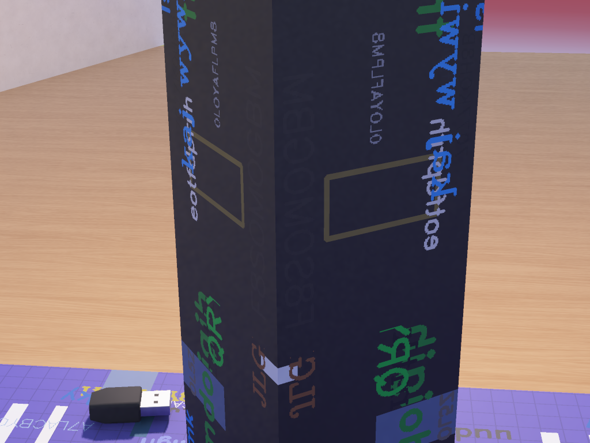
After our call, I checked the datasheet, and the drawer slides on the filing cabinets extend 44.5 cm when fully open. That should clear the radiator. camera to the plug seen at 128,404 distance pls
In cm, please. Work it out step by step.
Actual size ≈ 1.5 cm
Endpoints: (129, 386), (131, 422)
Size in the image = √((131 − 129)² + (422 − 386)²) = 36 px
Focal length ≈ 980 px
Depth = focal length × actual size ÷ size in the image = 980 × 1.5 ÷ 36 = 40.8 cm
